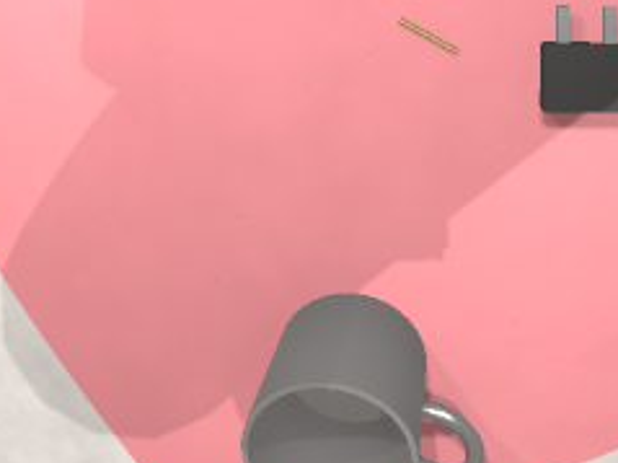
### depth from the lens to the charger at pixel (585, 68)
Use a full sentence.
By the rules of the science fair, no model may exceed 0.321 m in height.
The charger at pixel (585, 68) sits 0.342 m from the camera.

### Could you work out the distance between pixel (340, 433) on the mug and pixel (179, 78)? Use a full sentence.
Pixel (340, 433) on the mug and pixel (179, 78) are 0.21 m apart.

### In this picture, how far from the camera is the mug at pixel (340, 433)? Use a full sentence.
Along the camera's viewing axis, the mug at pixel (340, 433) is 0.435 m out.

